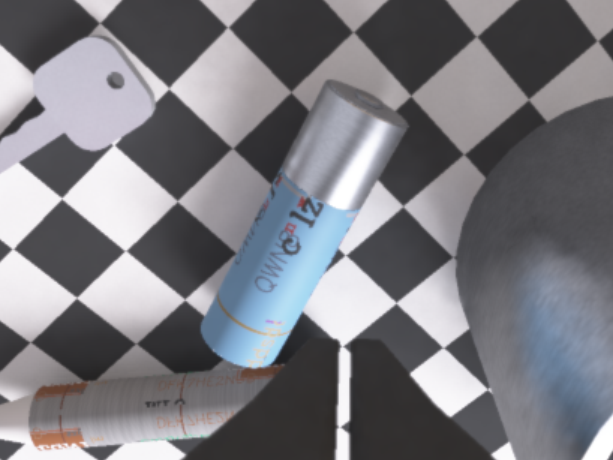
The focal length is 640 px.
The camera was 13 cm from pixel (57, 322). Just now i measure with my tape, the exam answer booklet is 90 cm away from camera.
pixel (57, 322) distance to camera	13 cm.
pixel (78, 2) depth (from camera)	10.5 cm.
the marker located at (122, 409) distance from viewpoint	12.4 cm.
